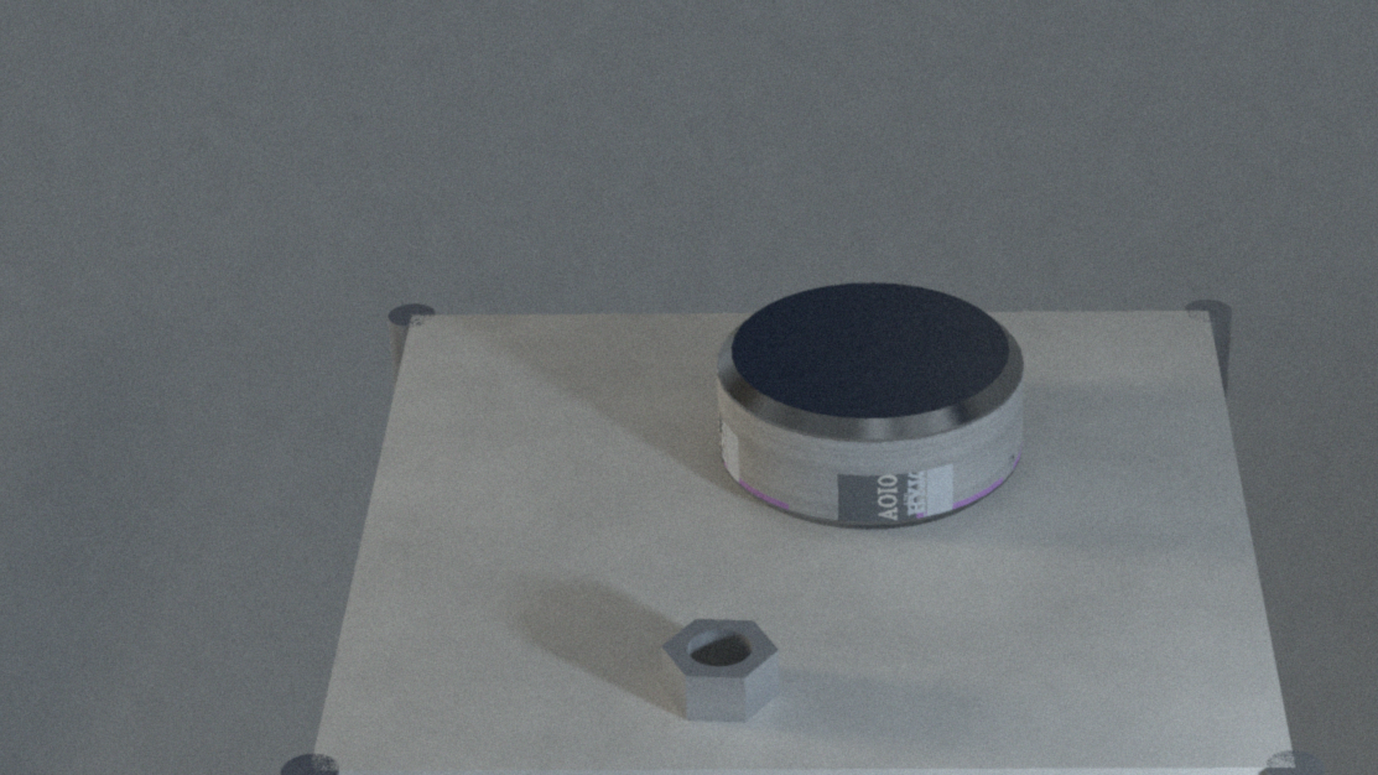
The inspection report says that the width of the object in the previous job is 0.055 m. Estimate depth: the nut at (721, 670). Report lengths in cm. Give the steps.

Actual span ≈ 2.9 cm
Endpoints: (663, 670), (778, 670)
Apparent span = 778 - 663 = 115 px
Focal length ≈ 3430 px
Distance from the camera = focal length × actual span / apparent span = 3430 × 2.9 / 115 = 86.5 cm
